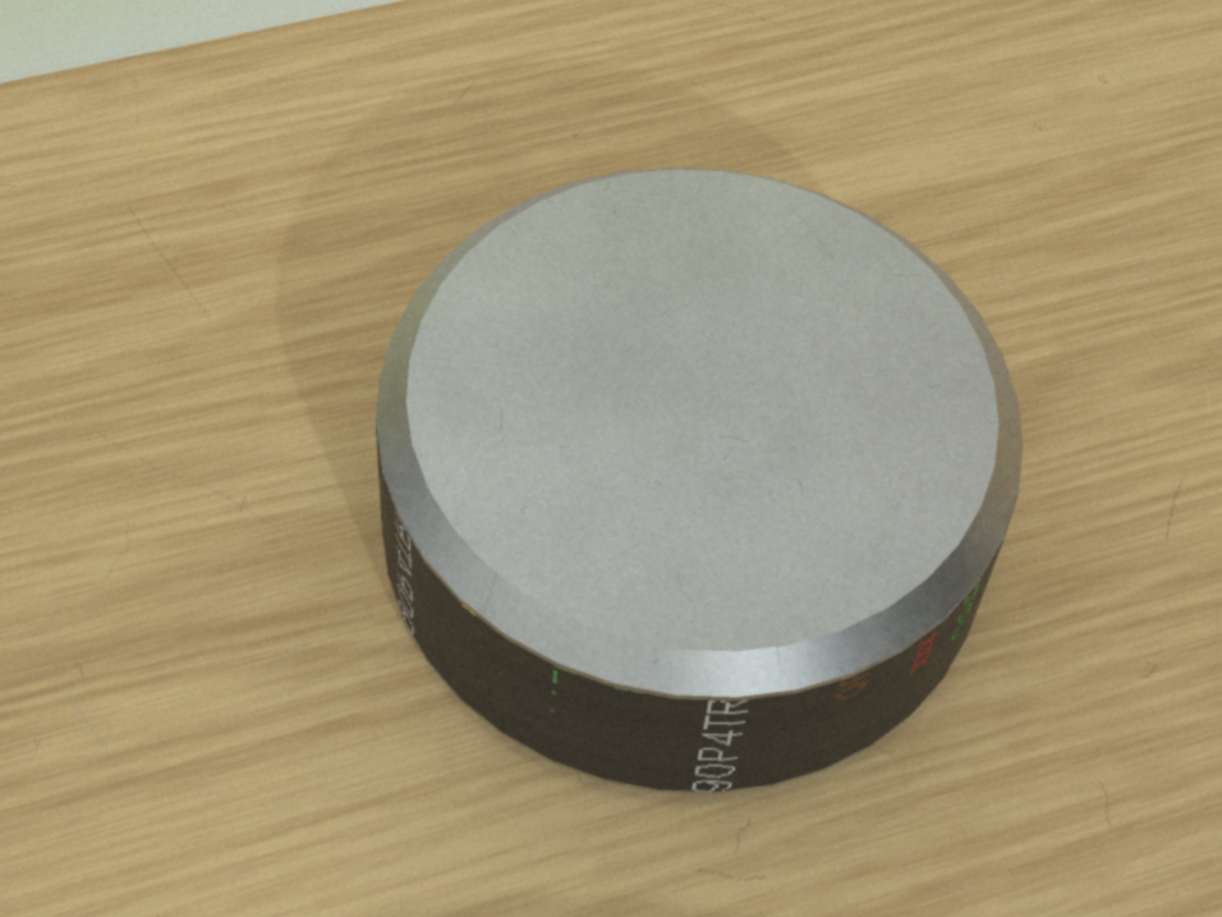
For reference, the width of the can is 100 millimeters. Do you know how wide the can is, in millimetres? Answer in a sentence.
The width of the can is 100 millimeters.

